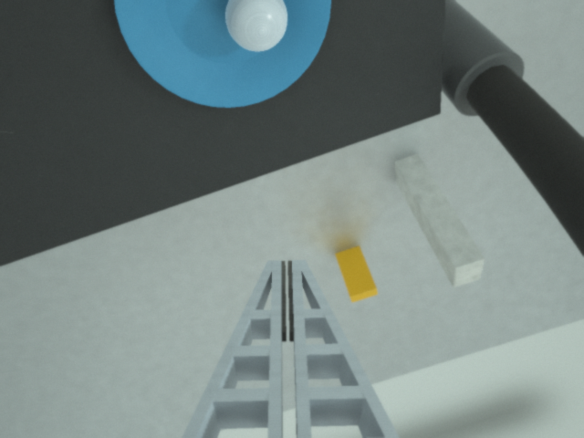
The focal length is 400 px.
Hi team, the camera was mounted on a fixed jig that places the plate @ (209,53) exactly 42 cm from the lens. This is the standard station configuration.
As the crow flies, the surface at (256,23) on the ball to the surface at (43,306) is 225 cm.
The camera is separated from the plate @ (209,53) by 42 cm.
